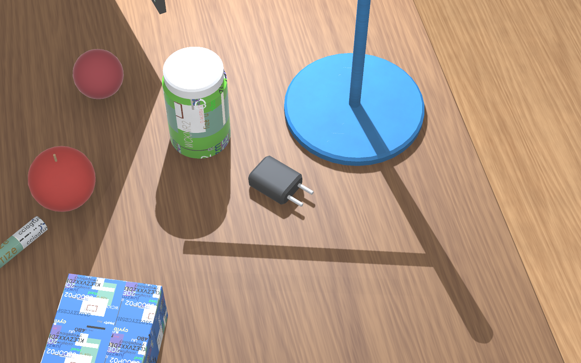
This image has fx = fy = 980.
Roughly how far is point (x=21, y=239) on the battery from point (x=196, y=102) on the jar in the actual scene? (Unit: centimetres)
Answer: 22.7 centimeters.
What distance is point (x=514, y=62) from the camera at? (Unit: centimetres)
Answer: 220.8 centimeters.
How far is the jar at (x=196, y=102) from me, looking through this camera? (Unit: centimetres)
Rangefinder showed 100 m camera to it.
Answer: About 100.2 centimeters, going by the photo. Is 100 m a typo?
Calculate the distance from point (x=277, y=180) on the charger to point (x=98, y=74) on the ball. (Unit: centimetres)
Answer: 23.6 centimeters.
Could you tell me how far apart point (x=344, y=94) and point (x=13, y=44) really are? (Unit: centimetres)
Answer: 40.3 centimeters.
